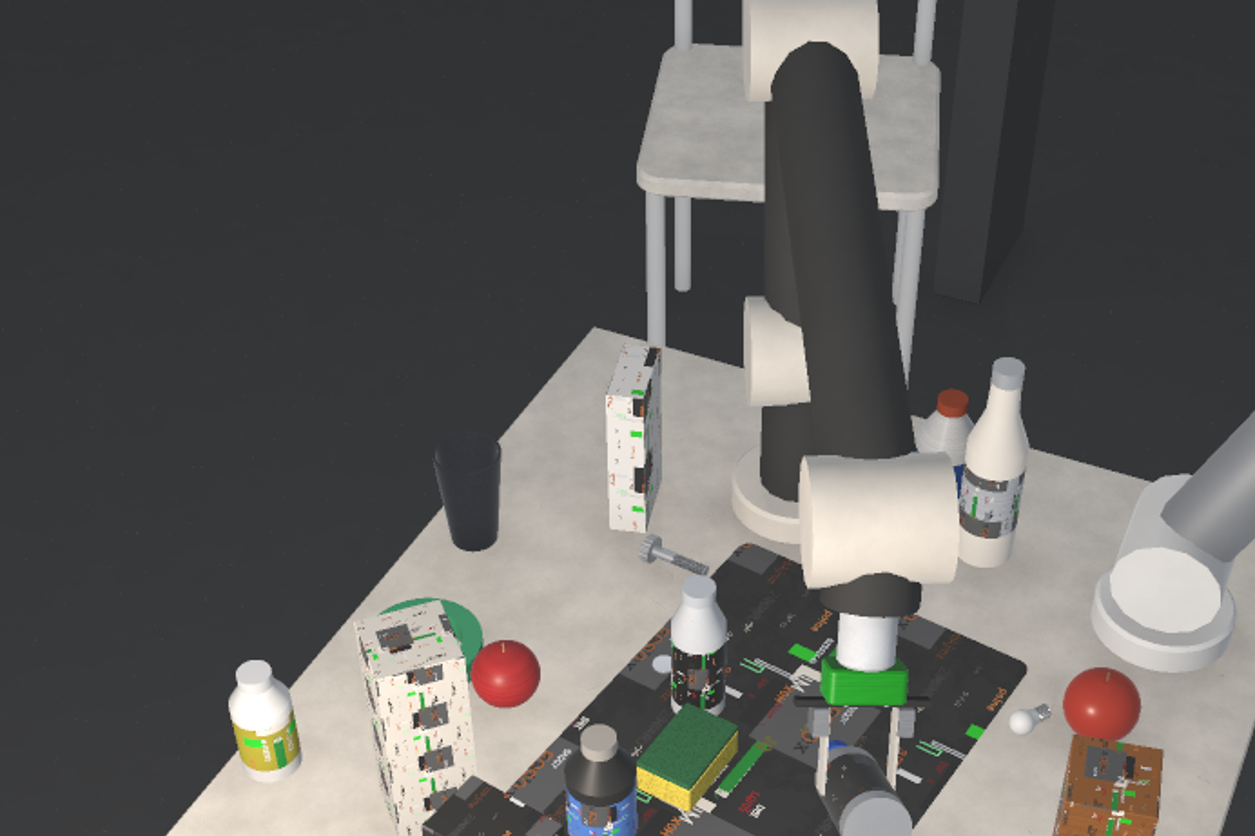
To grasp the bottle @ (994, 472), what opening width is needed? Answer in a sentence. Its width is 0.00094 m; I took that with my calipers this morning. Roughly 0.06 m. The 0.00094 m figure must have the wrong number or unit.
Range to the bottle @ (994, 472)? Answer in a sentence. That's 1.85 m.
